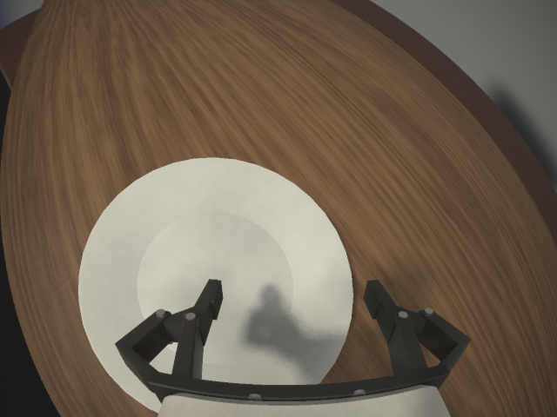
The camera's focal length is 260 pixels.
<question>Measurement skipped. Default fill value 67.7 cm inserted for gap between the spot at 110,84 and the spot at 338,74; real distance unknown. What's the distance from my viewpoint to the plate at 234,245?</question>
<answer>about 20.6 cm</answer>
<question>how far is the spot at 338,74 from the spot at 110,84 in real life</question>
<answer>about 34.8 cm</answer>
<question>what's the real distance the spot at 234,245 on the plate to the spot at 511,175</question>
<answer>about 61.6 cm</answer>
